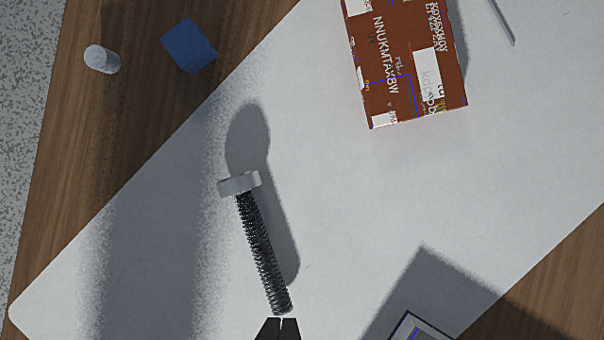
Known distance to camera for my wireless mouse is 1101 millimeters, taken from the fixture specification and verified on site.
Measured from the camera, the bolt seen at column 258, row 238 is 277 millimeters away.
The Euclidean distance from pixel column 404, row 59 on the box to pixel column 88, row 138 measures 235 millimeters.
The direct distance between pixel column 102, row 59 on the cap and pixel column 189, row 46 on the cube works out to 63 millimeters.
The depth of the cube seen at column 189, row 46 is 269 millimeters.
